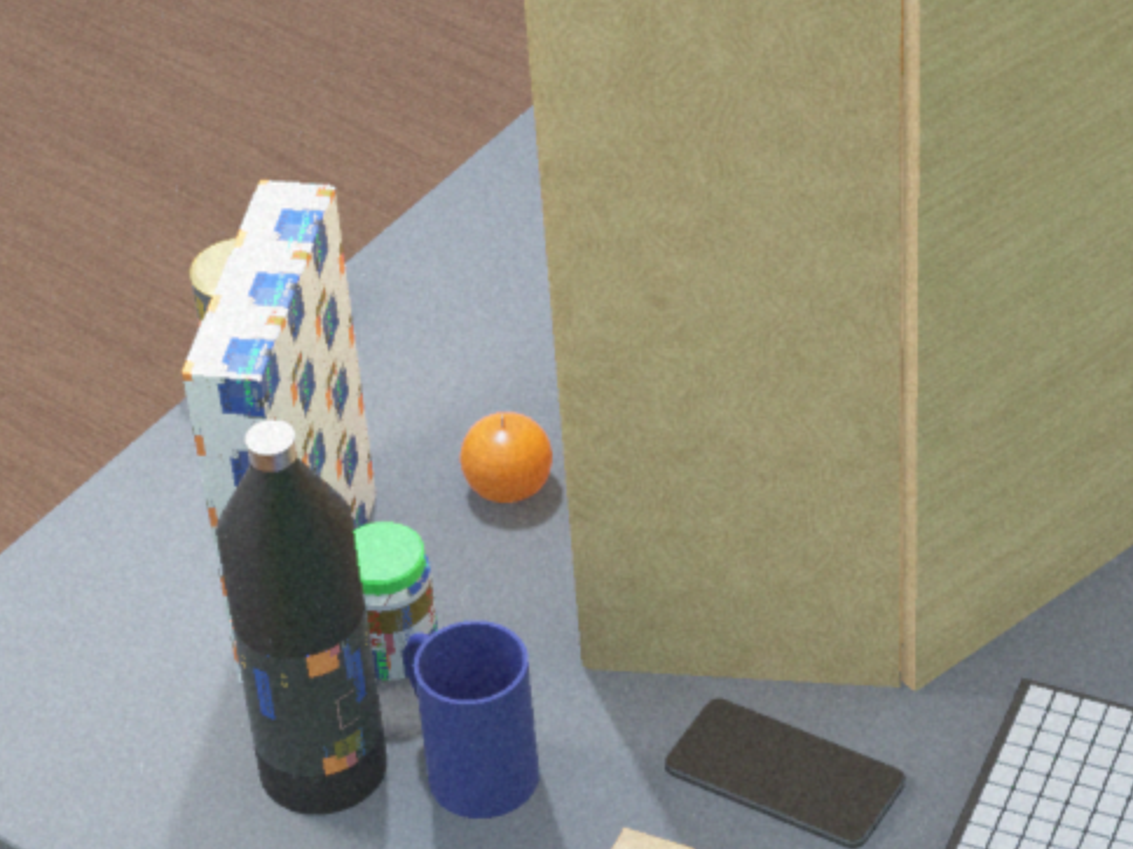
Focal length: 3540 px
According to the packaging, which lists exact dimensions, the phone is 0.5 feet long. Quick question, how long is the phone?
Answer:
0.5 feet.
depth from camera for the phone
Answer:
Roughly 7.9 feet.
